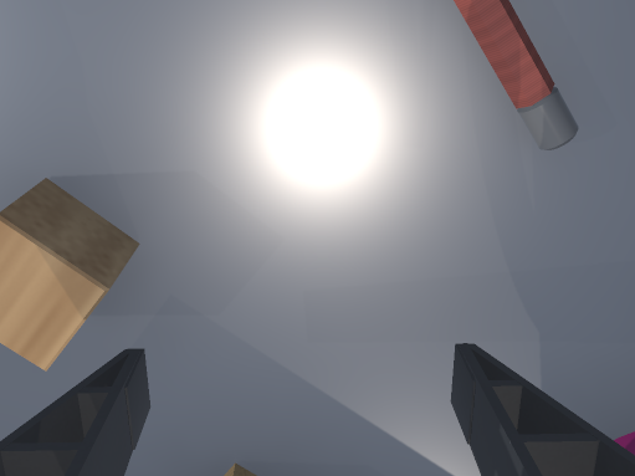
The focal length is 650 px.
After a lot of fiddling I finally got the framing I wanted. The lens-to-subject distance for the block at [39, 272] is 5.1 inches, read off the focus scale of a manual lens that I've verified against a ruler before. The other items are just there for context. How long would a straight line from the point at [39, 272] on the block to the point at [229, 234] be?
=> Approximately 1.7 inches
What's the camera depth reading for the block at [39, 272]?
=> 5.1 inches
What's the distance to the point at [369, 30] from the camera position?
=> Approximately 5.4 inches
